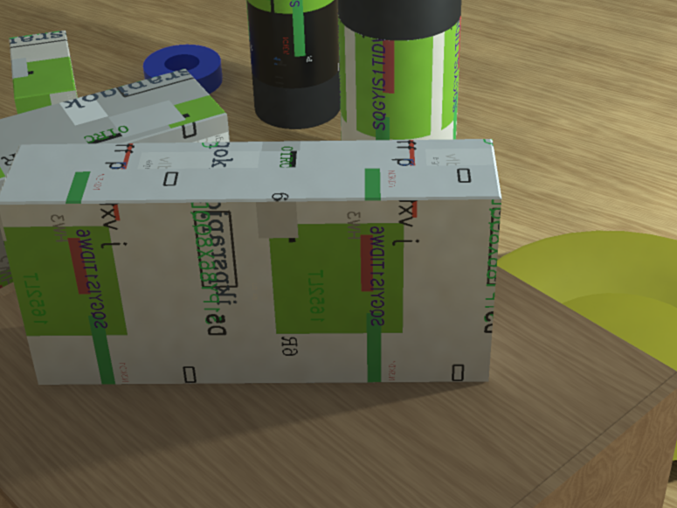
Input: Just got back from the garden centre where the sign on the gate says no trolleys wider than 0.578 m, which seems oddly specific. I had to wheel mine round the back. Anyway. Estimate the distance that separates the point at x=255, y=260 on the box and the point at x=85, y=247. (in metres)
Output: 0.064 m
